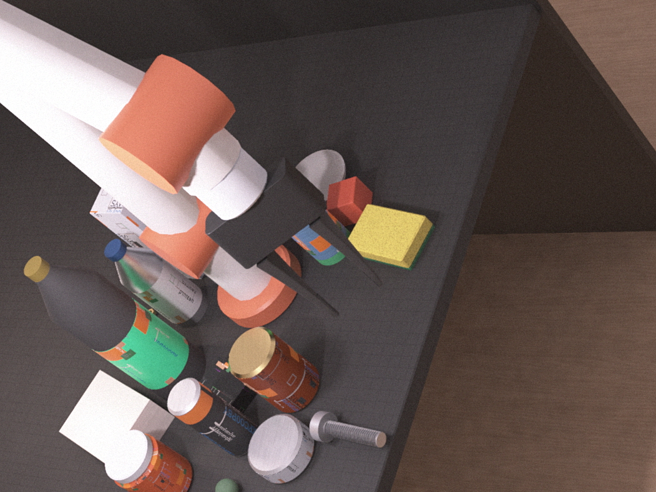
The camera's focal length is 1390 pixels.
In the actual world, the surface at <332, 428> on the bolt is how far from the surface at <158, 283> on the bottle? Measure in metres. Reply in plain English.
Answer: Estimated: 0.38 m.
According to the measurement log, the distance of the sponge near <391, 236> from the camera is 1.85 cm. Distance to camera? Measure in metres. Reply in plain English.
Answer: That 1.85 cm doesn't fit this picture. I'd estimate 1.85 m.
